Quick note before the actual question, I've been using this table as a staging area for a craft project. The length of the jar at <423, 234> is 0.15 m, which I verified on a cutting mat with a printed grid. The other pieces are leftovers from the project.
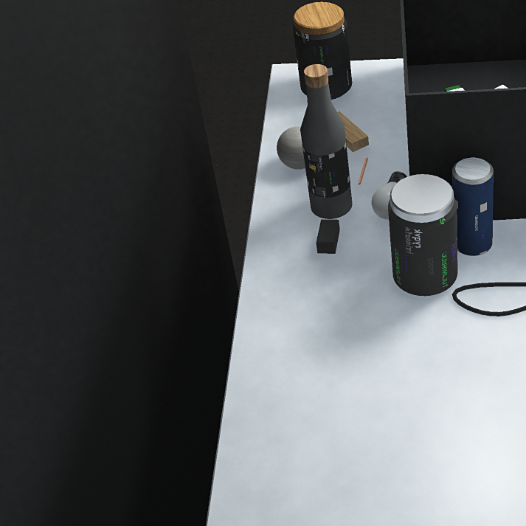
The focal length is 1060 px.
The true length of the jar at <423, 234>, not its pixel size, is 0.15 m.
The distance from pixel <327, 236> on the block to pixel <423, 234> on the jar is 0.18 m.
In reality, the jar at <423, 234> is 0.08 m wide.
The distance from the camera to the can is 1.3 m.
